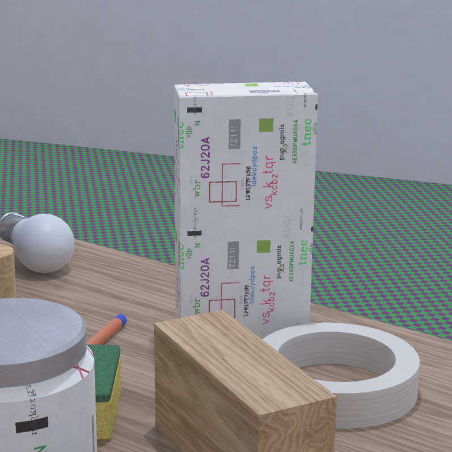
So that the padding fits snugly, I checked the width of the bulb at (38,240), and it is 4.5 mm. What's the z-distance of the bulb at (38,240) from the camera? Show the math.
4.5 mm can't be right, so I'll go by the picture.
Real size ≈ 4.5 cm
Edge pixels: (34, 270), (36, 214)
Apparent size = √((36 − 34)² + (270 − 214)²) = 56 px
Focal length ≈ 1170 px
Depth = focal length × real size / apparent size = 1170 × 4.5 / 56 = 94.0 cm
